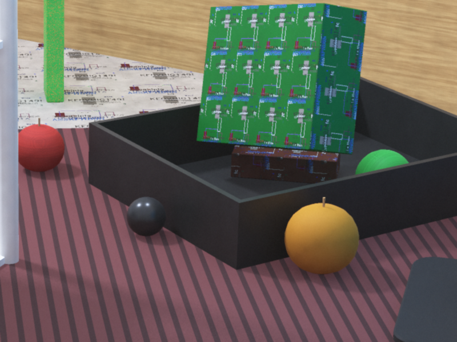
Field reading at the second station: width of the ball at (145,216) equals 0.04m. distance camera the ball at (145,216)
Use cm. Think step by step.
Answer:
True size ~ 4.0 cm (your figure)
Opposite edges: (132, 230), (159, 203)
Apparent size = sqrt((159 - 132)**2 + (230 - 203)**2) = 38 px
Focal length ~ 1740 px
Depth = focal length * true size / apparent size = 1740 * 4.0 / 38 = 183.2 cm
